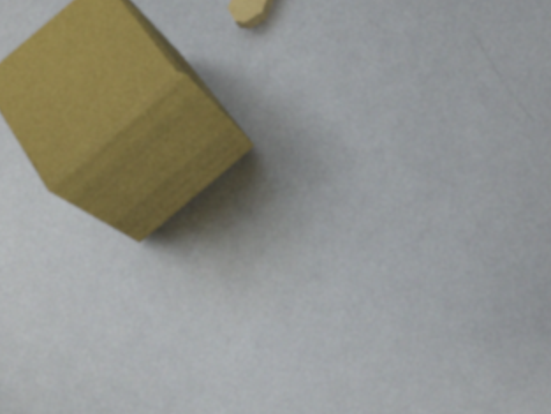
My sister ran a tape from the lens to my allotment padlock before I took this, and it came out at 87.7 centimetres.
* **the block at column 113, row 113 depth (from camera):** 13.9 centimetres
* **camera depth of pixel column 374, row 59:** 16 centimetres
